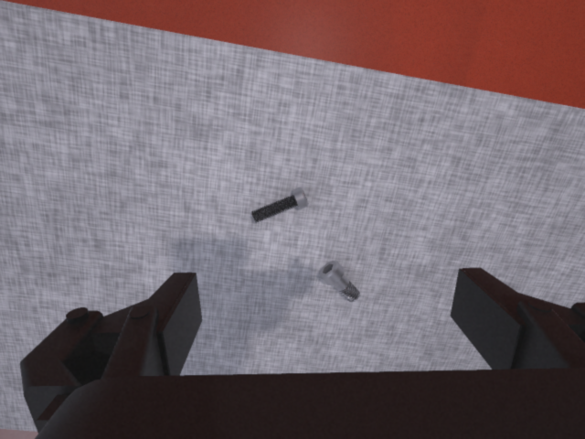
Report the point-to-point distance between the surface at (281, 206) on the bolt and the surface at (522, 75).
Roughly 1226 millimeters
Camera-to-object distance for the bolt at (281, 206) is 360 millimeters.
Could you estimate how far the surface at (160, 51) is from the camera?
Roughly 317 millimeters
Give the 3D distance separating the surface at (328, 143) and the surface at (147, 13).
Roughly 1005 millimeters
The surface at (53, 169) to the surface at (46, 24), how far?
Roughly 147 millimeters
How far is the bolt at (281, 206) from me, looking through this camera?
360 millimeters
